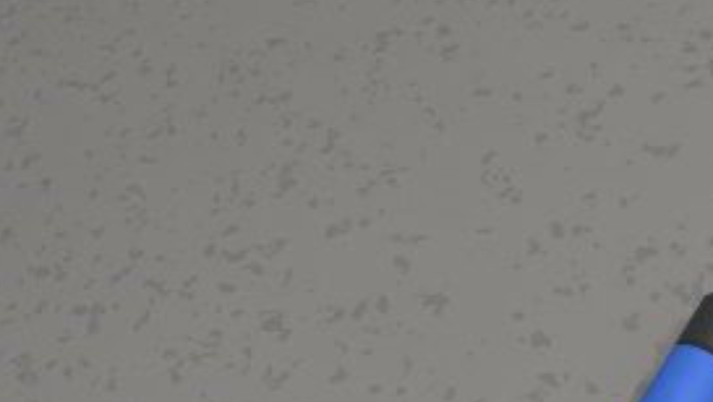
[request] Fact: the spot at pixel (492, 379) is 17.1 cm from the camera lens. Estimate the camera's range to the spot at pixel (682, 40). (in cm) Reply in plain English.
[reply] The depth of the spot at pixel (682, 40) is 20 cm.
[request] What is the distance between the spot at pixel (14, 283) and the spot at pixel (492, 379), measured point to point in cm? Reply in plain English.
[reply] The segment joining the spot at pixel (14, 283) and the spot at pixel (492, 379) has a length of 10 cm.
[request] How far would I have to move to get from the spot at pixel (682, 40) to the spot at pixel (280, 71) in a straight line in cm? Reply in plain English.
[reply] Measured point to point, the spot at pixel (682, 40) and the spot at pixel (280, 71) are 7.8 cm apart.
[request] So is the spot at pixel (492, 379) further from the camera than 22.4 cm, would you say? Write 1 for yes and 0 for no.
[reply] 0
